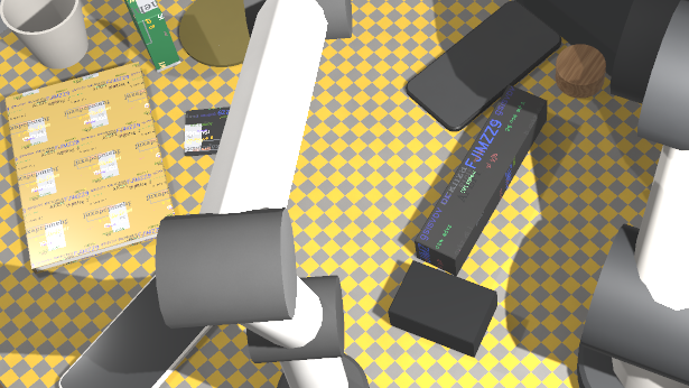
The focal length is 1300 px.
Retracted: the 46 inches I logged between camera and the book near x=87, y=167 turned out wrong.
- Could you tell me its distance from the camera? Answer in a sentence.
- The book near x=87, y=167 is at a depth of 51.1 inches.
